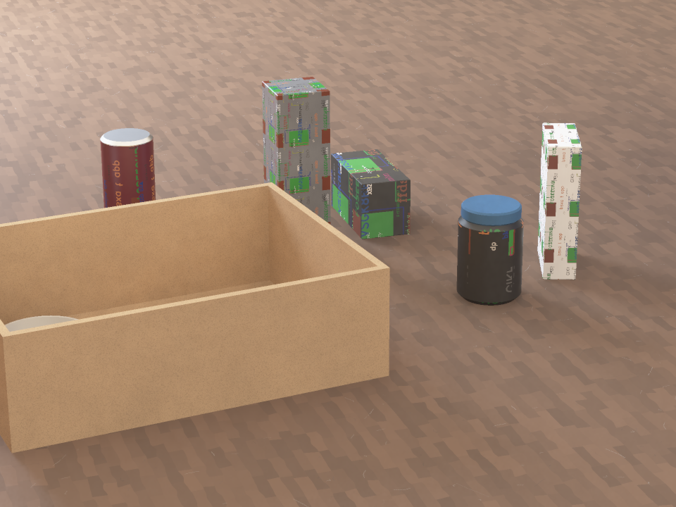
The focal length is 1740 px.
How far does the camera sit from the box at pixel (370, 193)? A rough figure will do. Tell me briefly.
The depth of the box at pixel (370, 193) is 7 feet.
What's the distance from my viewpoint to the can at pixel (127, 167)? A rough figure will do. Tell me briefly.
The can at pixel (127, 167) has a depth from the camera of 7 feet.
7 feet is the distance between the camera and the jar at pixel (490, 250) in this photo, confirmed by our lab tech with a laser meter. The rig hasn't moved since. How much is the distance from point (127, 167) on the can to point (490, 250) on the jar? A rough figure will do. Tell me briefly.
From point (127, 167) on the can to point (490, 250) on the jar it is 2 feet.
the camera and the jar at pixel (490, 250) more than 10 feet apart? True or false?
false
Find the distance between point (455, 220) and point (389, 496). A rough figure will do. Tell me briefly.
A string stretched from point (455, 220) to point (389, 496) would measure 3 feet.
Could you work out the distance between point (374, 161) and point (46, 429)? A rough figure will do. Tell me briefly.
A straight line from point (374, 161) to point (46, 429) would be 3 feet long.
